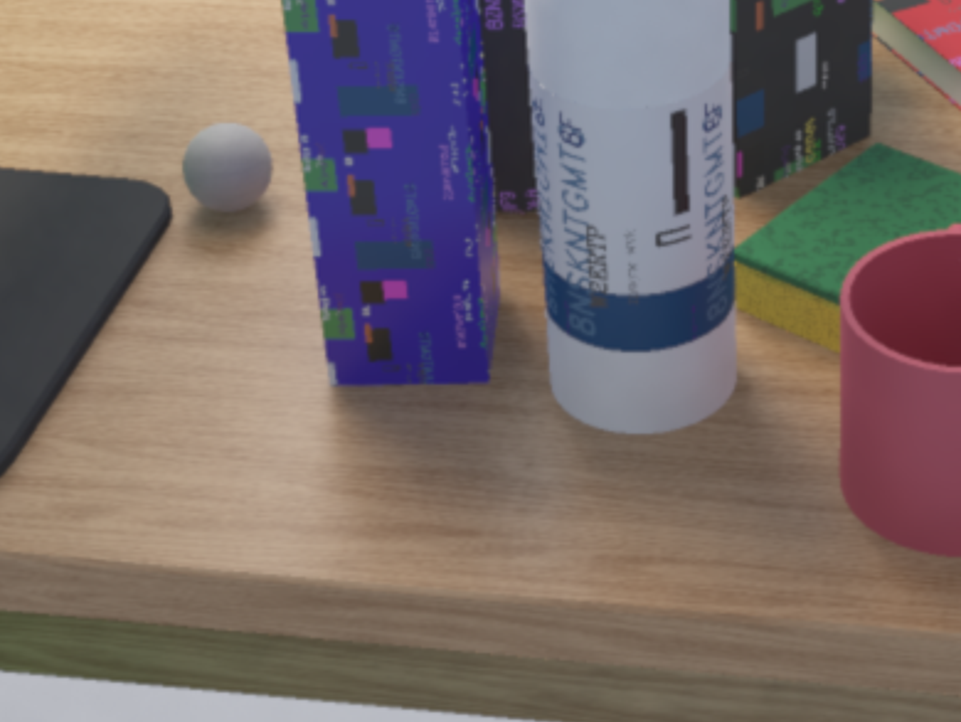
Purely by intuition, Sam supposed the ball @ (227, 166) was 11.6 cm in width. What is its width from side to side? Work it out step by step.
Distance ~ 113.9 cm
Endpoints: (183, 167), (272, 167)
Span in the image = 272 - 183 = 89 px
Focal length ~ 2570 px
True span = distance * span in the image / focal length = 113.9 * 89 / 2570 = 3.9 cm
